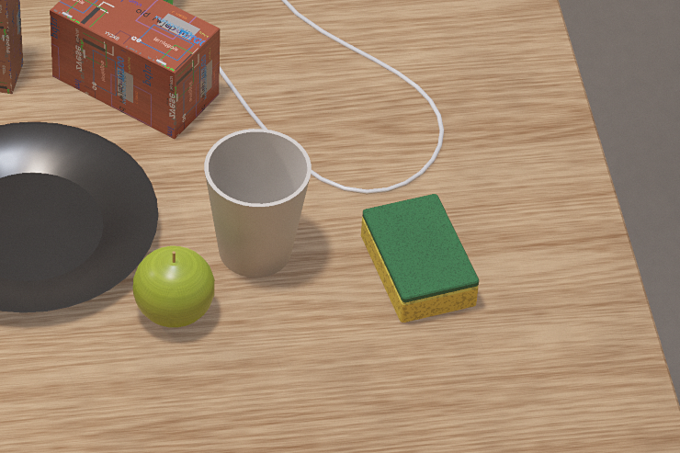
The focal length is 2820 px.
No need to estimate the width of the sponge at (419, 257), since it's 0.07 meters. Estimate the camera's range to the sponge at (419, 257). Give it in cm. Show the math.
Physical size ≈ 7.0 cm (from the question)
Edges: (380, 275), (458, 239)
Size in the image = √((458 - 380)² + (275 - 239)²) = 86 px
Depth = focal length · physical size / size in the image = 2820 · 7.0 / 86 = 229.5 cm
